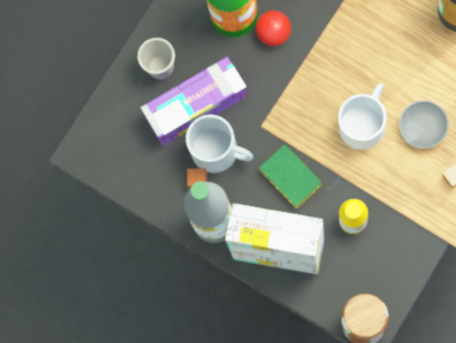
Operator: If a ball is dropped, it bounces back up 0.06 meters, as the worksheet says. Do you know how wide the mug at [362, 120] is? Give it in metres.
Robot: Around 0.09 meters, I'd say.
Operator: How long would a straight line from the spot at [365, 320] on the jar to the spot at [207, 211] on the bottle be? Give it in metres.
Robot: About 0.34 meters, straight-line.
